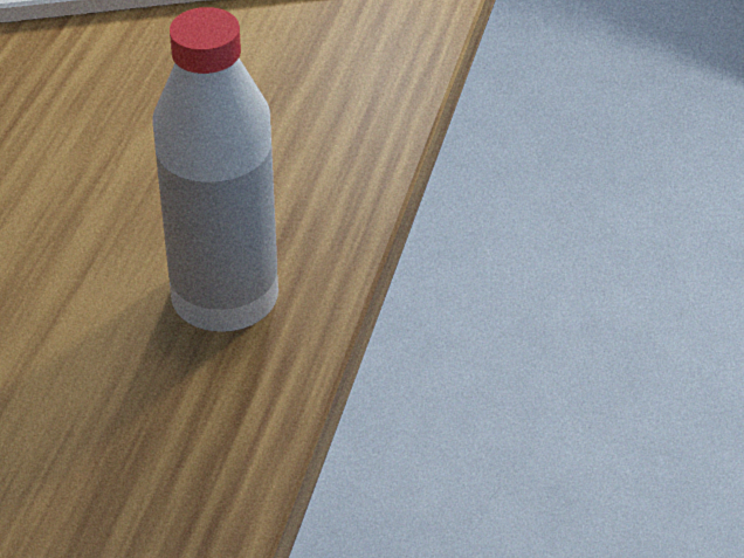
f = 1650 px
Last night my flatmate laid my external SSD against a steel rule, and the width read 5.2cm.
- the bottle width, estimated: 5.1cm
